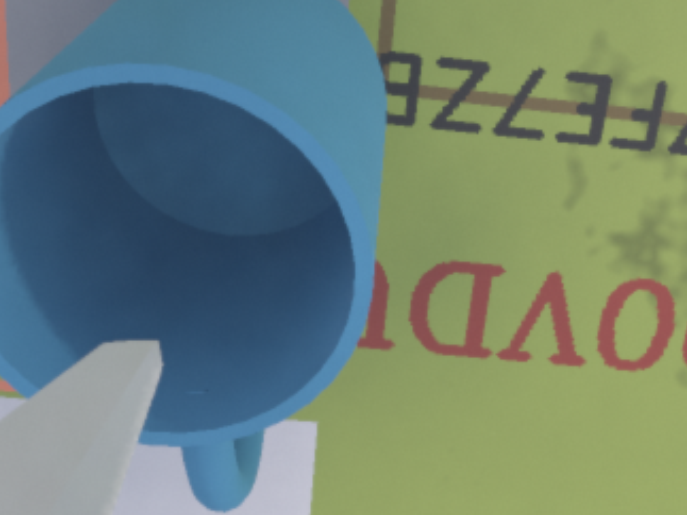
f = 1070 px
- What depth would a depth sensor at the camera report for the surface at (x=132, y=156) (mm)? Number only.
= 259
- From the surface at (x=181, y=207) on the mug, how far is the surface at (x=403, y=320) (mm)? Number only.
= 63
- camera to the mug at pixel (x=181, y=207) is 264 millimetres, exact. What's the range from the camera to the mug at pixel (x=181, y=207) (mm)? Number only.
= 264
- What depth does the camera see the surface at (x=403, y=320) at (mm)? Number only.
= 279
